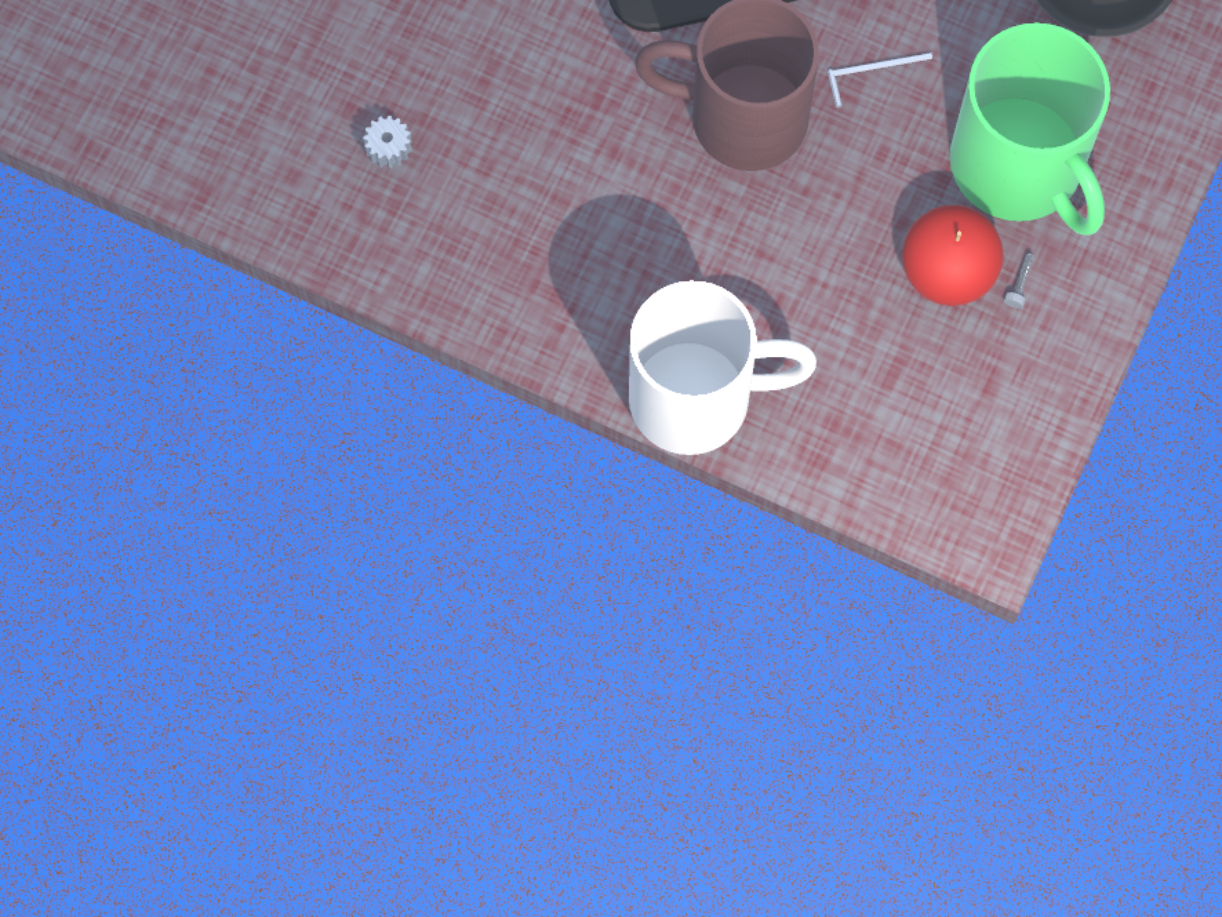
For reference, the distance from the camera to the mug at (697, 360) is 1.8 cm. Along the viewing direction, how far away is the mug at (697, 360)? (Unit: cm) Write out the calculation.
1.8 cm can't be right, so I'll go by the picture.
Physical size ≈ 9.1 cm
Edges: (632, 413), (751, 319)
Apparent size = √((751 - 632)² + (413 - 319)²) = 152 px
Focal length ≈ 3200 px
Depth = focal length · physical size / apparent size = 3200 · 9.1 / 152 = 191.6 cm
